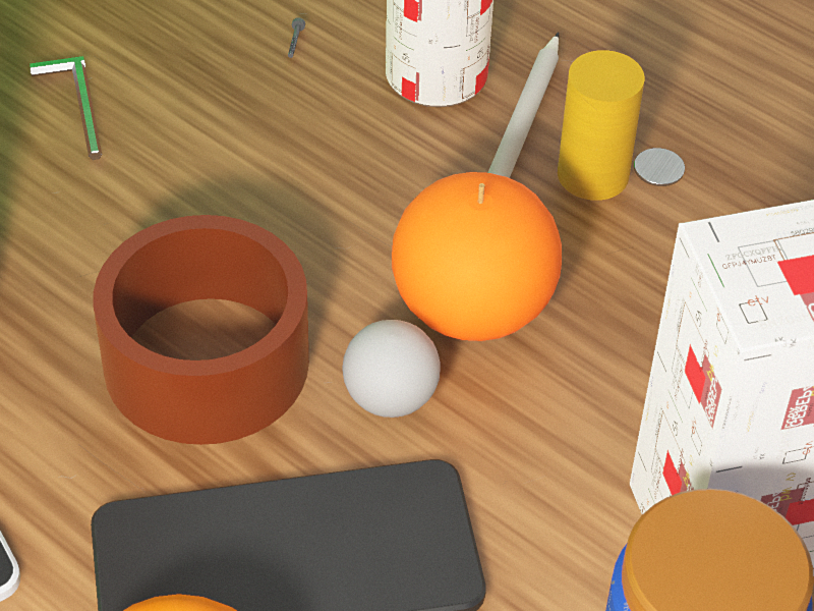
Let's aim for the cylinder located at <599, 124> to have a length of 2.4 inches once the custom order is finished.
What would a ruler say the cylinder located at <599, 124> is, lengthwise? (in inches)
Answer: 2.9
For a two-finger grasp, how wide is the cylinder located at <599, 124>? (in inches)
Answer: 1.4
